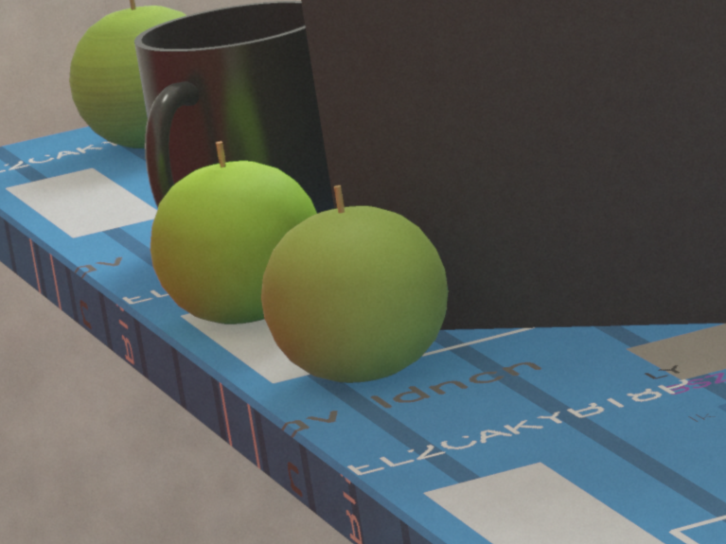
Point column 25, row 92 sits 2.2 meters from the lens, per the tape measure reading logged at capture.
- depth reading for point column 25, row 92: 2.2 meters.
